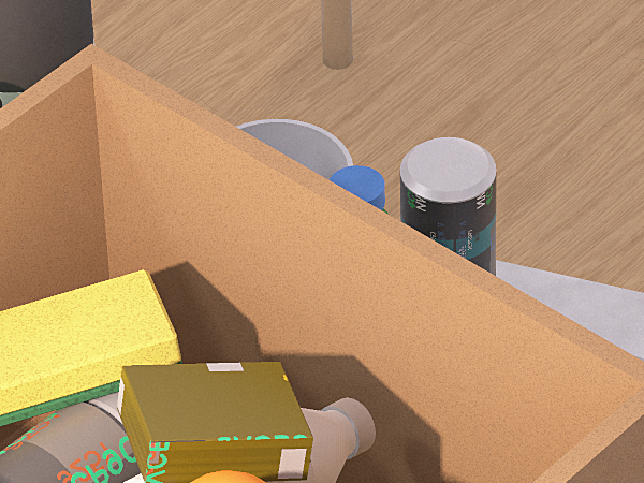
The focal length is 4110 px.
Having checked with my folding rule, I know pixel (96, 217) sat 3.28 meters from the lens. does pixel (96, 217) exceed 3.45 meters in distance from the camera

no

